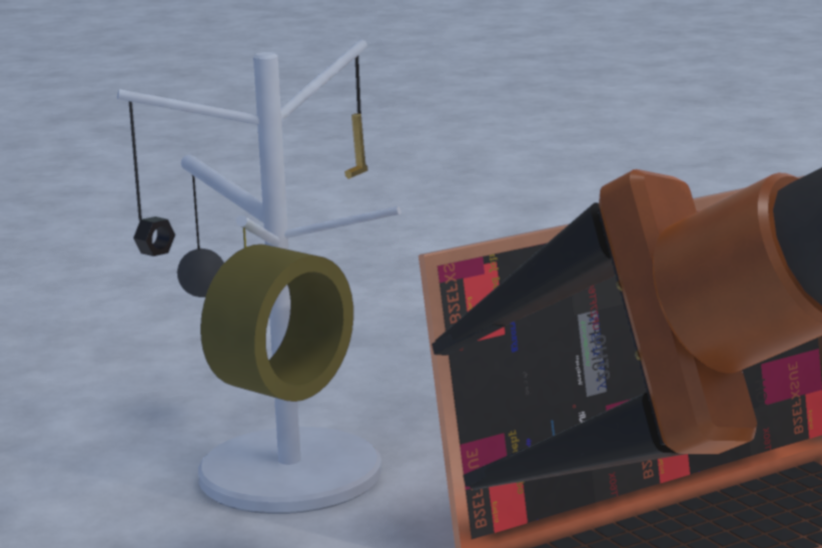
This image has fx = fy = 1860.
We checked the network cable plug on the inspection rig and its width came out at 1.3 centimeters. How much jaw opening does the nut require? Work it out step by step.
Depth ≈ 135.2 cm
Endpoints: (136, 229), (171, 243)
Apparent size = √((171 - 136)² + (243 - 229)²) = 38 px
Physical size = depth × apparent size / focal length = 135.2 × 38 / 1860 = 2.8 cm
